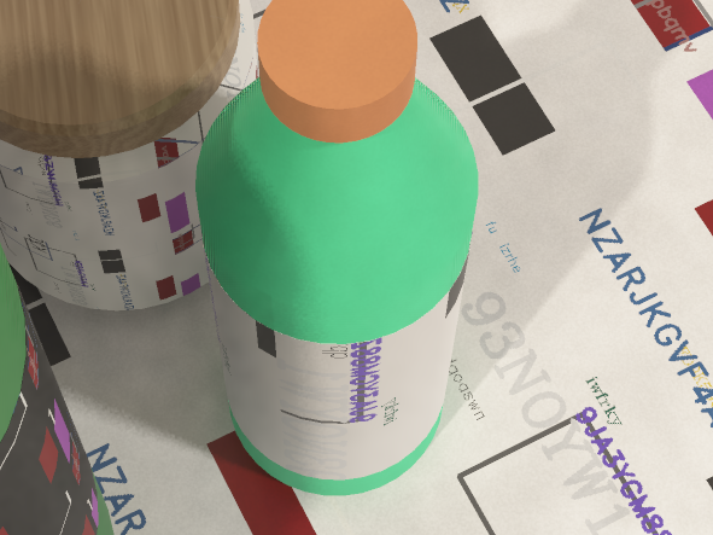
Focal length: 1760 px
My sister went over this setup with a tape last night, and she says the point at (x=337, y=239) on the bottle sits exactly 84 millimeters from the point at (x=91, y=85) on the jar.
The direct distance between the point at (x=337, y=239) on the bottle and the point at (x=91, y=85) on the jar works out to 84 millimeters.
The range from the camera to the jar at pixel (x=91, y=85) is 371 millimeters.
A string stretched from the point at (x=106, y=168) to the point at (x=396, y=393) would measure 79 millimeters.
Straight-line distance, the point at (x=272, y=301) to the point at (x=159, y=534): 119 millimeters.
